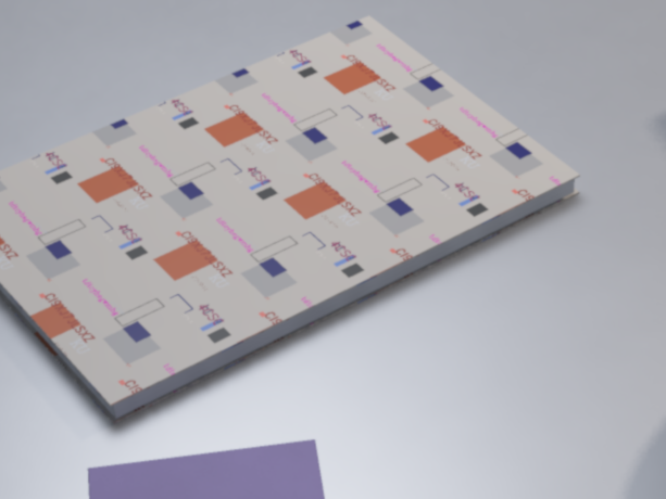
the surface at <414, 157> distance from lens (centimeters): 97
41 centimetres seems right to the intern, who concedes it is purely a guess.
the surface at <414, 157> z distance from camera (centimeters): 97
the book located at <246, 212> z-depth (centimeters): 94.5
